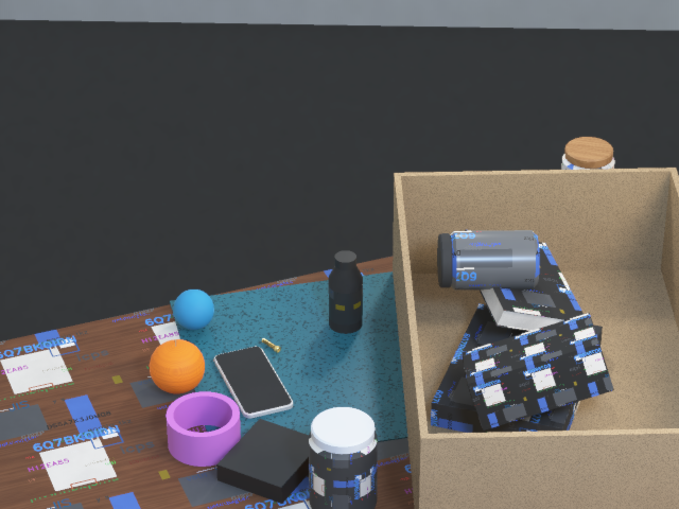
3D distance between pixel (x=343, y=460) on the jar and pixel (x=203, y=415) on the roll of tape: 0.3 m
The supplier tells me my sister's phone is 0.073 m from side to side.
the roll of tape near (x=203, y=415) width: 0.1 m
